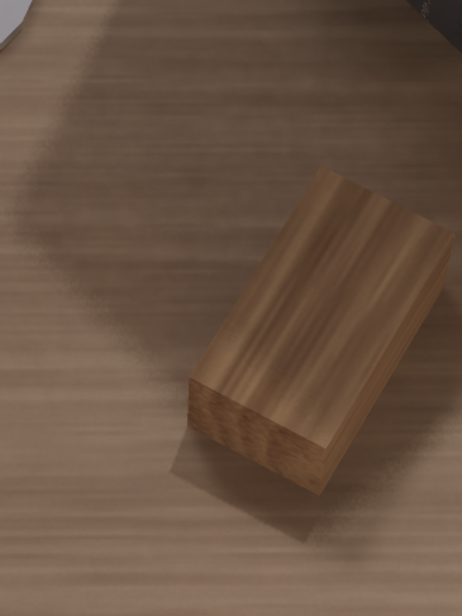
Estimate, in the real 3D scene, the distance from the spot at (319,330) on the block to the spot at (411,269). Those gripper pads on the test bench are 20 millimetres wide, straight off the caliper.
18 millimetres
